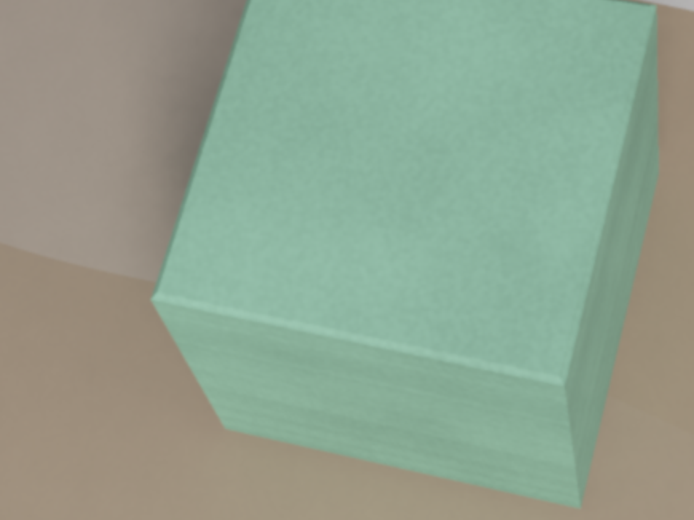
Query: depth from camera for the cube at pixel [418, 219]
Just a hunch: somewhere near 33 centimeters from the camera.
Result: 24.1 centimeters
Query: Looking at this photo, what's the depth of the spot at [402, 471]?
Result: 27.9 centimeters
